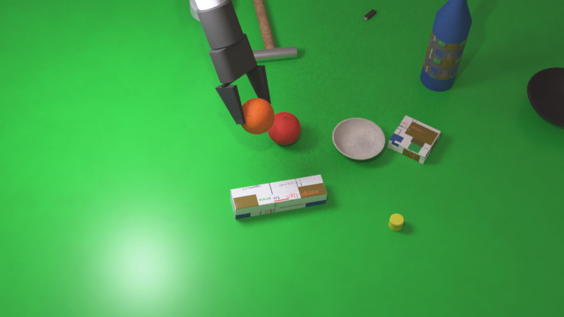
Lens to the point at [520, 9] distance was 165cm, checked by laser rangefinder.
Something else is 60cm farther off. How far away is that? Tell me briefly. Going by the figure you gave, it's 225cm.
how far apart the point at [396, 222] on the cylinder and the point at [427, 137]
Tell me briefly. Going straight from the point at [396, 222] on the cylinder to the point at [427, 137] covers 17cm.
